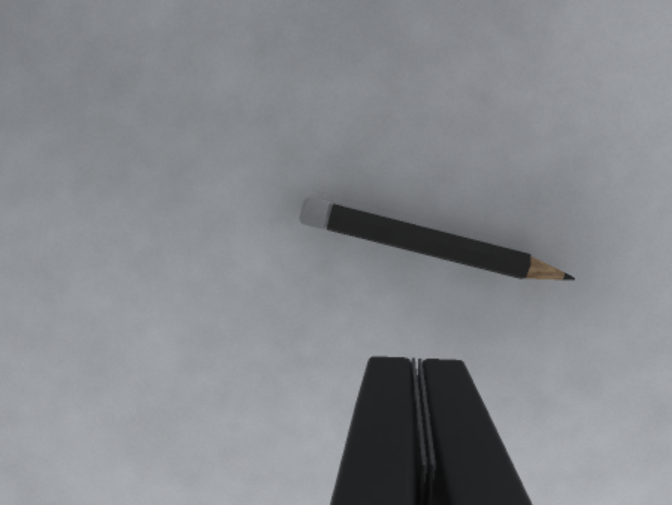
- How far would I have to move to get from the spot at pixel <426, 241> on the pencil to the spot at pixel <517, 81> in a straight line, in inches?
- ~2.1 inches
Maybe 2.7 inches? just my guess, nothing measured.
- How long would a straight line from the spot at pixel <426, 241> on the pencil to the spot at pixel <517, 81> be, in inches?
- ~2.1 inches
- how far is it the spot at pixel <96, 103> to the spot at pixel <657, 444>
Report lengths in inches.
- ~8.7 inches
